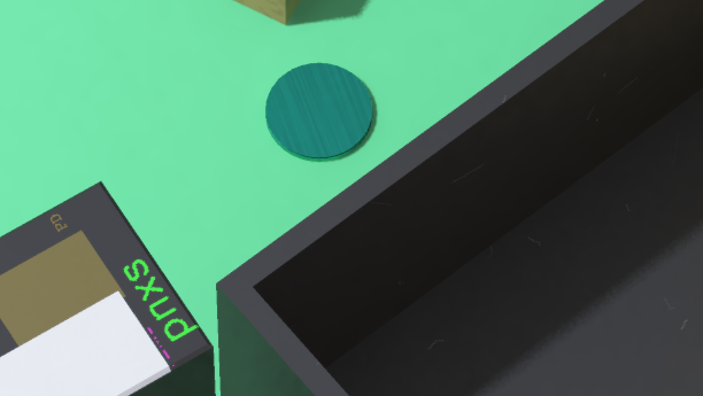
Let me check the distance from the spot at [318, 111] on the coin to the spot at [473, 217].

5.7 centimeters

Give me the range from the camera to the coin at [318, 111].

105.7 centimeters

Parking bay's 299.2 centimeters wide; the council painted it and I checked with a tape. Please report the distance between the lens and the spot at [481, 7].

107.2 centimeters

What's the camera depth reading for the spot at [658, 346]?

103.1 centimeters

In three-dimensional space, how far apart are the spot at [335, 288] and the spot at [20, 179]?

9.6 centimeters

